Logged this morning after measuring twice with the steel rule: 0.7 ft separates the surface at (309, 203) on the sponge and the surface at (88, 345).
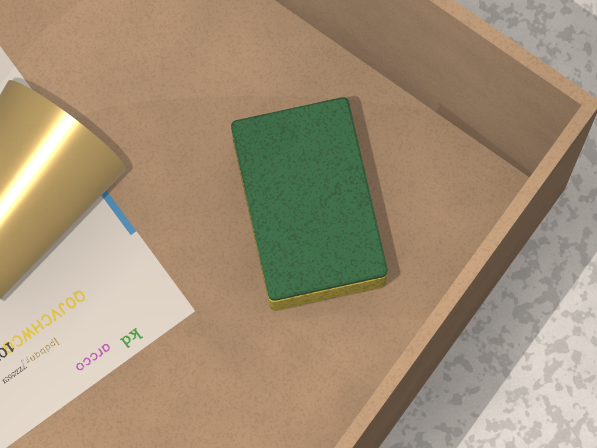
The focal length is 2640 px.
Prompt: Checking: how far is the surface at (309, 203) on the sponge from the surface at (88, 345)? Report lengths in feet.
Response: 0.7 ft

